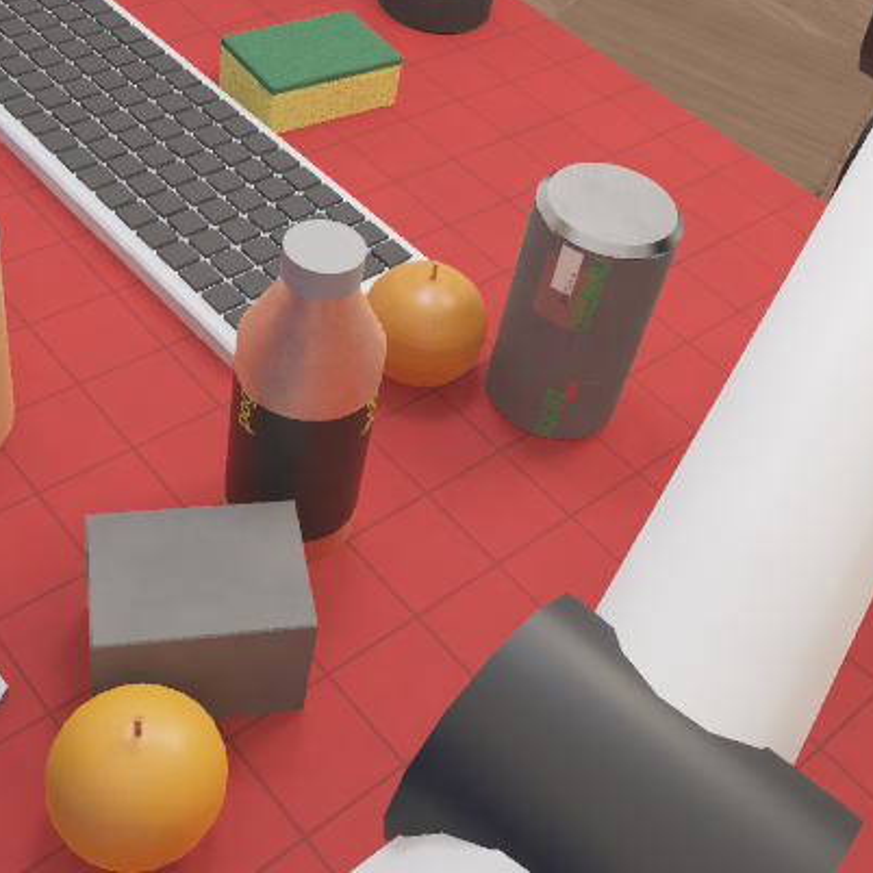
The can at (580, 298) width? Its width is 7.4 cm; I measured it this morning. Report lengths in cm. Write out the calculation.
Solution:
Actual size = 7.4 cm (given)
No estimate is needed, so the answer is 7.4 cm.
